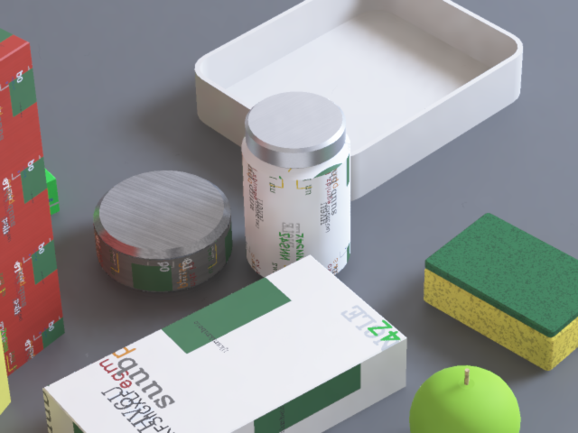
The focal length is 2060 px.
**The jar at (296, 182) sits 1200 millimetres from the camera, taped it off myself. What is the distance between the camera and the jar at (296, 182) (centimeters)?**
120 centimeters.

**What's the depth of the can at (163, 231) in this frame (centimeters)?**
It's 124.8 centimeters away.

